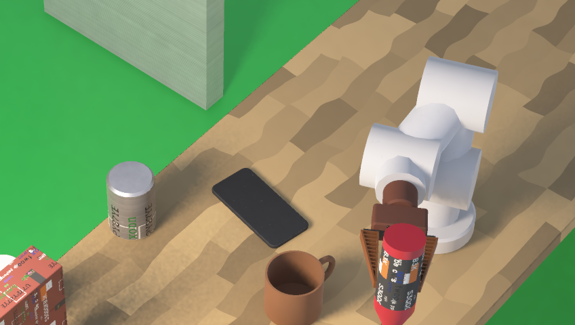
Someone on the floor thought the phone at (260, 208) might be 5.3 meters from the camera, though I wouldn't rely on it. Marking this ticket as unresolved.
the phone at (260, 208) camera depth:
2.98 meters.
